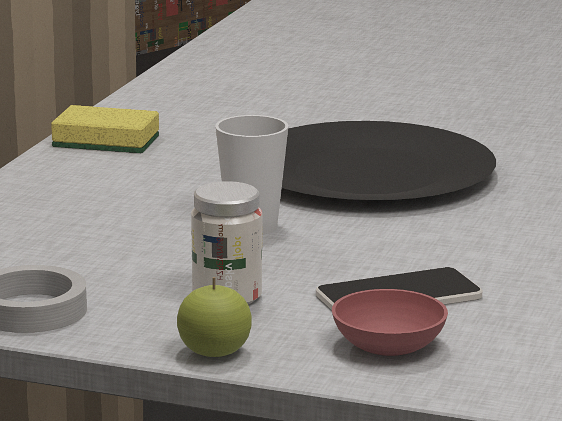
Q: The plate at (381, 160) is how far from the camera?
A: approx. 217 cm
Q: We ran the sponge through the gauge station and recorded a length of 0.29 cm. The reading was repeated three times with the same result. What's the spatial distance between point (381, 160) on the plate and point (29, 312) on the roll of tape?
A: approx. 57 cm
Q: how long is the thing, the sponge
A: It looks closer to 12 cm, so I'd double-check that 0.29 cm.
